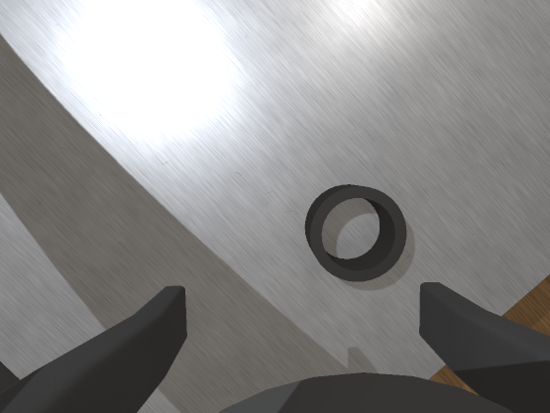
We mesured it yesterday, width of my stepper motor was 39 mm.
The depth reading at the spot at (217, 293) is 409 mm.
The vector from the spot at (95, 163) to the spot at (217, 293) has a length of 205 mm.
